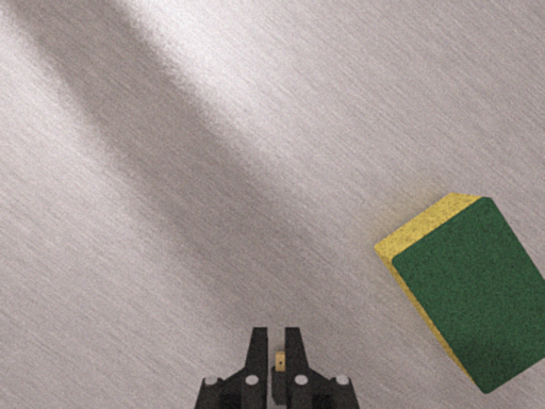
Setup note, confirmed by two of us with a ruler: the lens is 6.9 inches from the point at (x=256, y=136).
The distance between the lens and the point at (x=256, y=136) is 6.9 inches.
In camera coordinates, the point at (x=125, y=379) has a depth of 7.5 inches.
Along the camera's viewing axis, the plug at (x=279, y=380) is 7.1 inches out.
